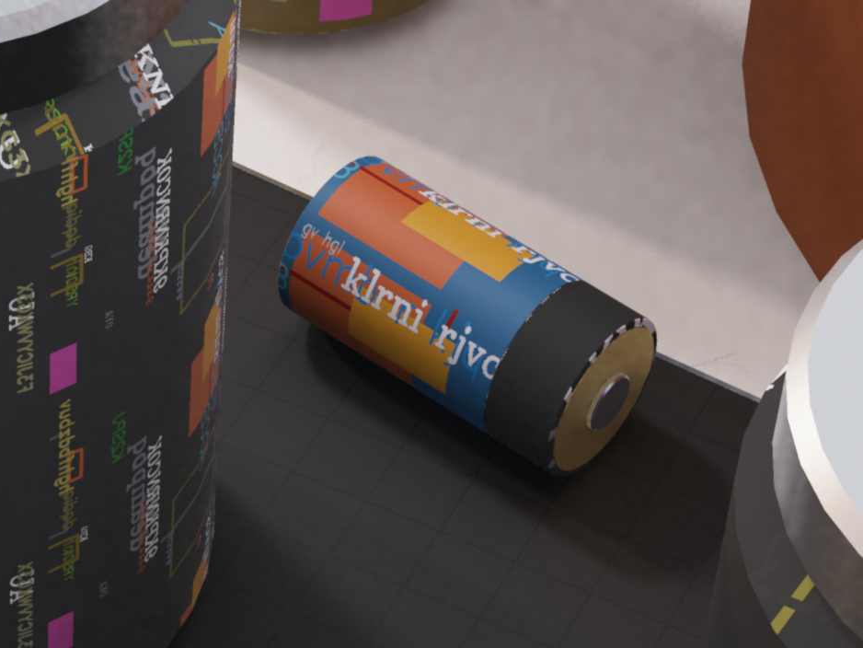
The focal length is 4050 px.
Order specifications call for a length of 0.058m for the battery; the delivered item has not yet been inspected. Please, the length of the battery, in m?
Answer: 0.055
